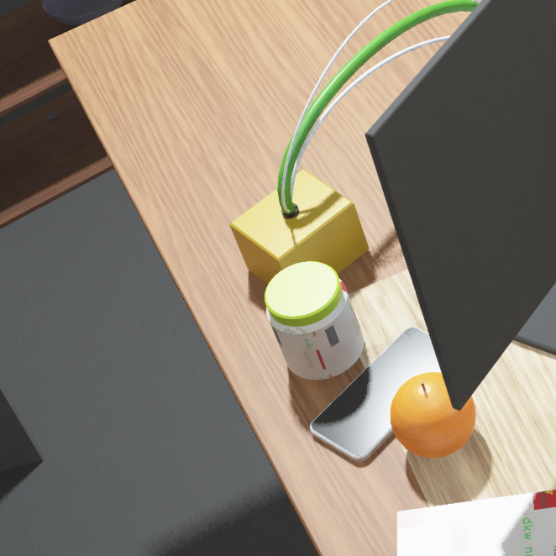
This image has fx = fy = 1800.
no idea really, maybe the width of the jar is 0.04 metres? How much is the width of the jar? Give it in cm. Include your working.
Distance from the camera ≈ 174.0 cm
Edge pixels: (275, 335), (351, 305)
Apparent size = √((351 − 275)² + (335 − 305)²) = 82 px
Physical size = distance from the camera × apparent size ÷ focal length = 174.0 × 82 ÷ 1800 = 7.9 cm
